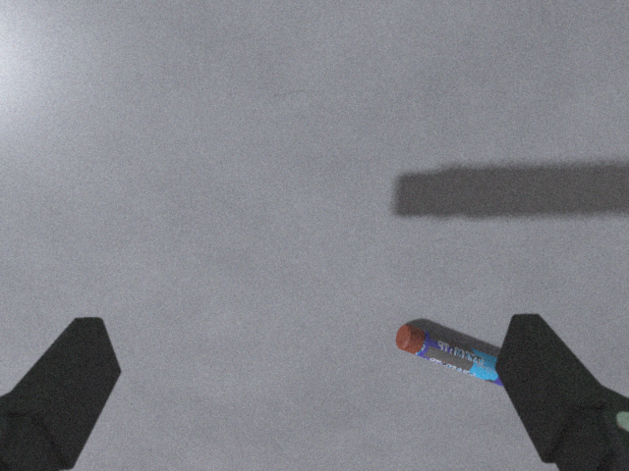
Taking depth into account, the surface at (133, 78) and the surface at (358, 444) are 25 cm apart.
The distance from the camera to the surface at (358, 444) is 26 cm.
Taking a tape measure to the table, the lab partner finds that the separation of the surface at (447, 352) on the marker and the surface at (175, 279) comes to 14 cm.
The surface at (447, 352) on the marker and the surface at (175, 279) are 14 cm apart.
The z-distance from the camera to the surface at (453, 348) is 20 cm.
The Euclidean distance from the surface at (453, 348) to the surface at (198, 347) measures 13 cm.
